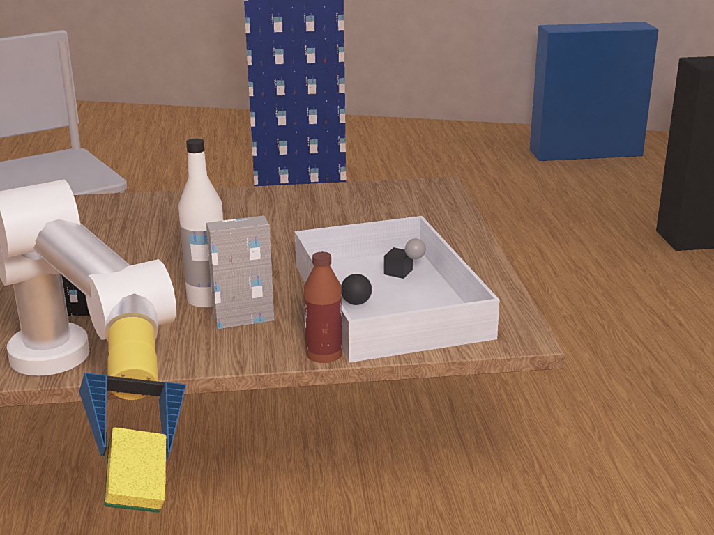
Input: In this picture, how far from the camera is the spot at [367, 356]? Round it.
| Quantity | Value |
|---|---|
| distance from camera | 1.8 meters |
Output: The answer is 1.8 meters.
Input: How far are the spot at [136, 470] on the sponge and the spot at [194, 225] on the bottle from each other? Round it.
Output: 0.68 meters
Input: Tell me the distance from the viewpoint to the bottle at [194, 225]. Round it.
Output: 1.92 meters.
